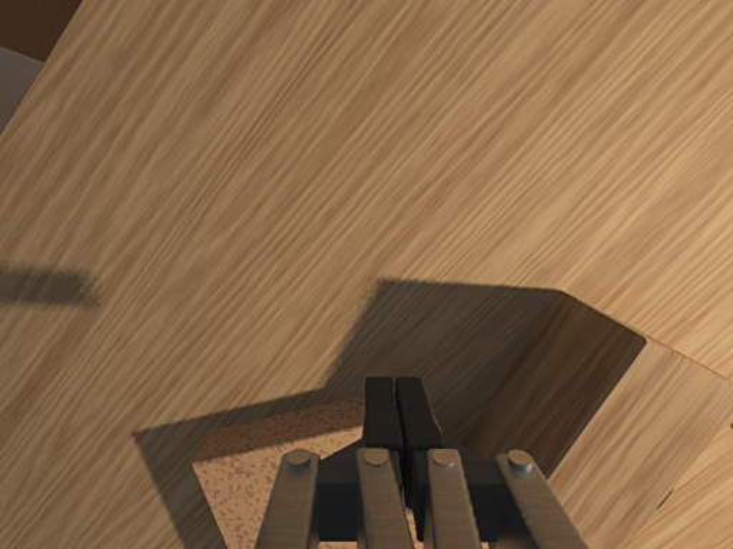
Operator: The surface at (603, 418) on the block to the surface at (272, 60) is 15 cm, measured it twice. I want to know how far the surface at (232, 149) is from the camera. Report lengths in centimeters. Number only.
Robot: 13.7
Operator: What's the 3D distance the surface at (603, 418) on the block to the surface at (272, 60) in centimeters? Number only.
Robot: 15
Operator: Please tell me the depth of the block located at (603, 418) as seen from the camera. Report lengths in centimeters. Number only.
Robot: 10.4
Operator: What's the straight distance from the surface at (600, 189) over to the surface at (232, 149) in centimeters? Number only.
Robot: 13.3
